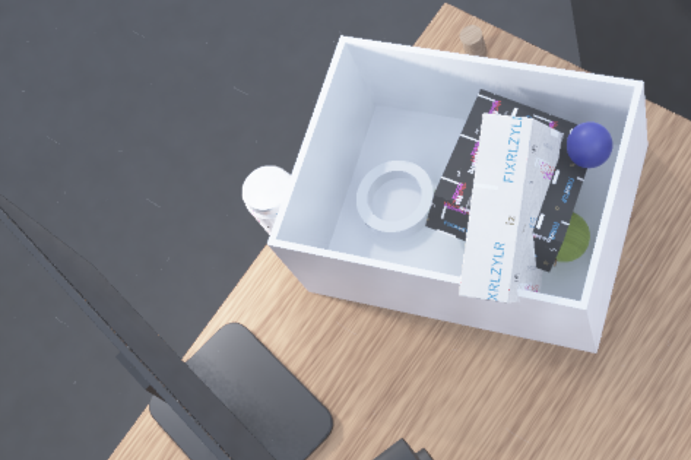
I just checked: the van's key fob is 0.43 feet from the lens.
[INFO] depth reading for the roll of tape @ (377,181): 5 feet
